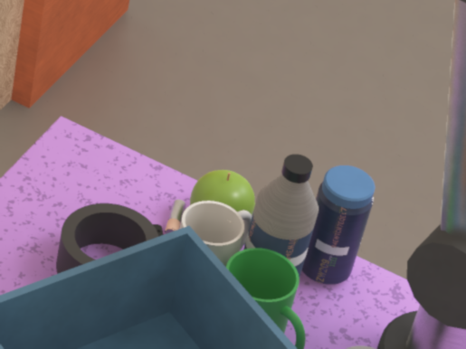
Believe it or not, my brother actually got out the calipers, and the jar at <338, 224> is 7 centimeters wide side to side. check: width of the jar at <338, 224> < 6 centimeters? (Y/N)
N

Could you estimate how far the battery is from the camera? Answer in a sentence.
The camera is 272 centimeters from the battery.

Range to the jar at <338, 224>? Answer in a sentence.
The camera is 261 centimeters from the jar at <338, 224>.

